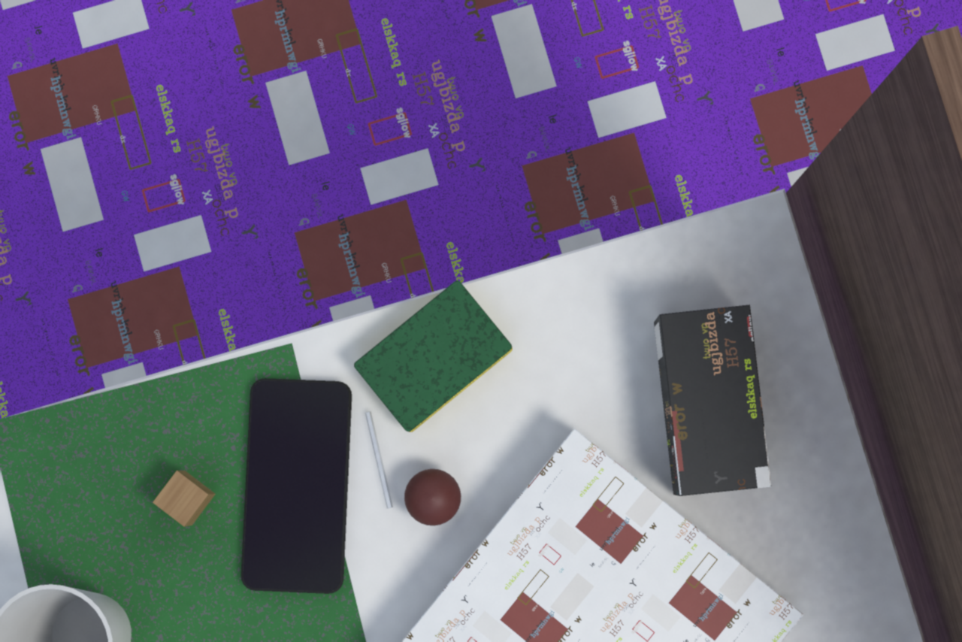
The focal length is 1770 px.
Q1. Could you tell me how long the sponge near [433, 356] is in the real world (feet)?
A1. 0.3 feet

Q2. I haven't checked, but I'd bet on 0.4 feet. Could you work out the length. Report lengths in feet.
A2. 0.3 feet

